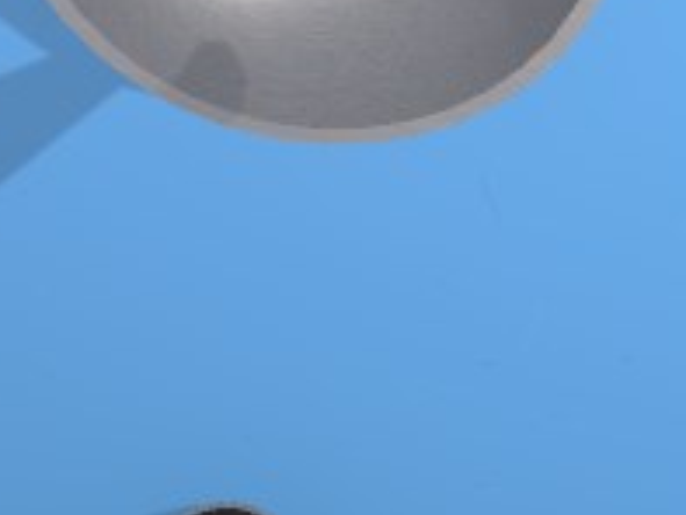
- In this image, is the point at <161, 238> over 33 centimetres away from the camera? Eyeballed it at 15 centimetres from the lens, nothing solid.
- Nope.
